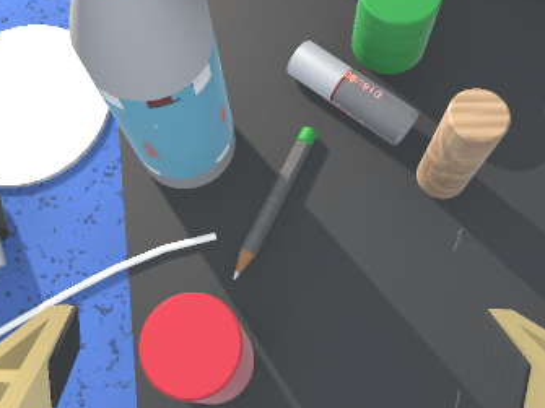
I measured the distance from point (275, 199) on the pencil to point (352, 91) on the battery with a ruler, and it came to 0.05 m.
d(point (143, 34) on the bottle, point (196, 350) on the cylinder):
0.084 m.
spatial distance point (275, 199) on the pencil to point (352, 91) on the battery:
0.05 m.
